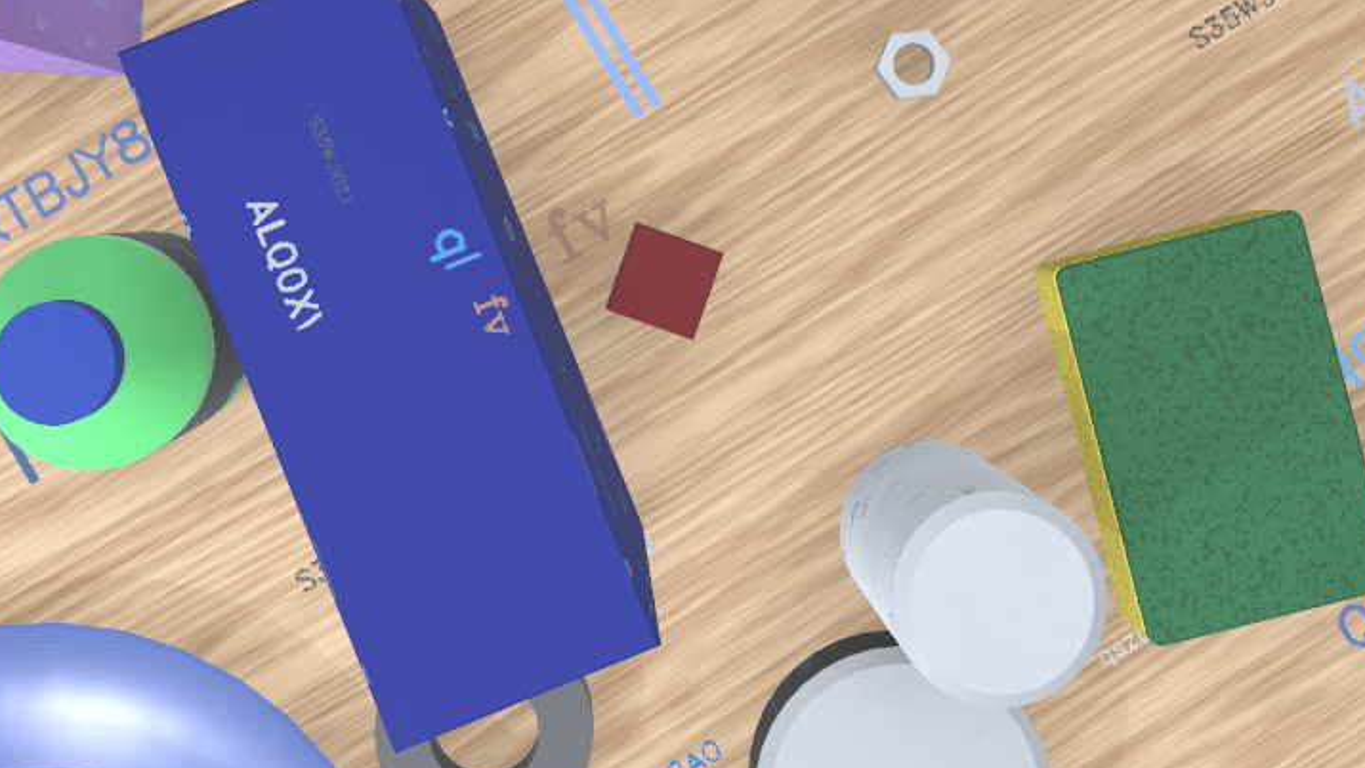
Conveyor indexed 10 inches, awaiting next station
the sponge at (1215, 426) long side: 4.4 inches
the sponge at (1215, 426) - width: 3 inches
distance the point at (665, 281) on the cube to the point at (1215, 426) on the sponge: 6.3 inches
